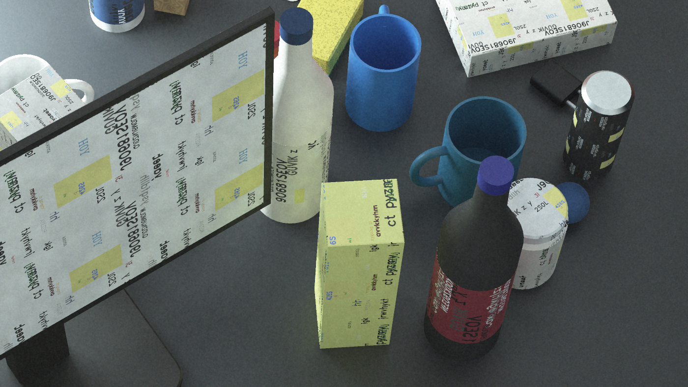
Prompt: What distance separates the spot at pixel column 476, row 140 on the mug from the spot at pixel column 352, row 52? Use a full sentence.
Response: The straight-line distance between the spot at pixel column 476, row 140 on the mug and the spot at pixel column 352, row 52 is 0.17 metres.

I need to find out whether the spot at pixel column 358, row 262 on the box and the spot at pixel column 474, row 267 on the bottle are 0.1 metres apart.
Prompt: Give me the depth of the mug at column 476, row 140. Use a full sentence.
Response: The z-distance from the camera to the mug at column 476, row 140 is 1.94 metres.

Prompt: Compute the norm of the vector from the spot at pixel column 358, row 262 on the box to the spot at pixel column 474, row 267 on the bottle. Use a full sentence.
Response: Measured in 3D, the distance from the spot at pixel column 358, row 262 on the box to the spot at pixel column 474, row 267 on the bottle is 0.11 metres.

